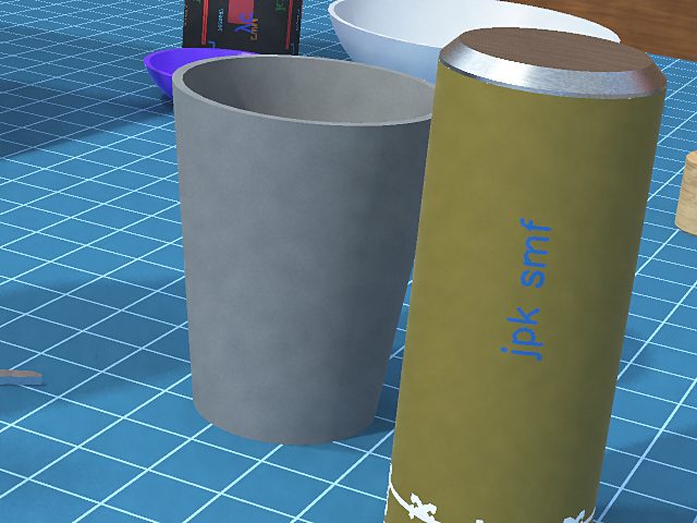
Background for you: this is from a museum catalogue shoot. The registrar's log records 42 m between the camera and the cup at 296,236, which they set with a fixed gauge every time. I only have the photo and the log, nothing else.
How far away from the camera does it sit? That 42 m doesn't fit this picture. I'd estimate 42 centimeters.
